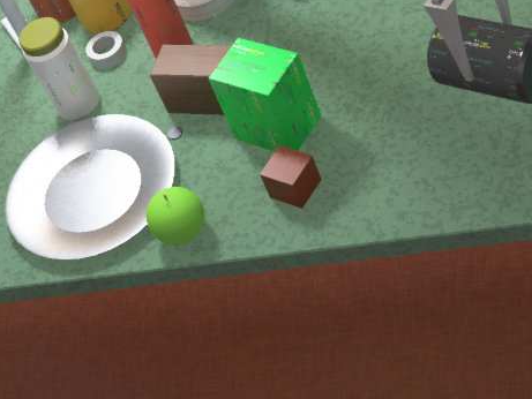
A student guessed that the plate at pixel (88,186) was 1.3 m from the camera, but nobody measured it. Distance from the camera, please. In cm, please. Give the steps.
Actual size ≈ 21.6 cm
Endpoints: (14, 237), (164, 137)
Size in the image = √((164 − 14)² + (237 − 137)²) = 180 px
Focal length ≈ 1340 px
Depth = focal length × actual size / size in the image = 1340 × 21.6 / 180 = 160.8 cm
